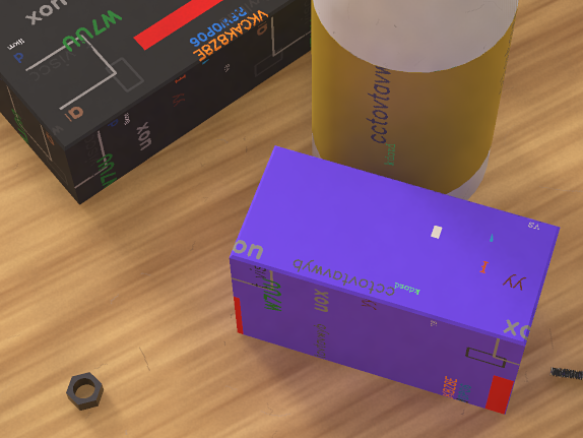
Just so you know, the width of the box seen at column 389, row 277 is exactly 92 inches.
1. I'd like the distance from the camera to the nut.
18.3 inches, roughly.
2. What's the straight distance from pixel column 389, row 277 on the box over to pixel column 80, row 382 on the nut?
Approximately 4.2 inches.
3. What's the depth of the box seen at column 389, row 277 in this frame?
It's about 16.8 inches away.
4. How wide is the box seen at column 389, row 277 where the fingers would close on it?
Roughly 3.4 inches. The 92 inches figure must have the wrong number or unit.
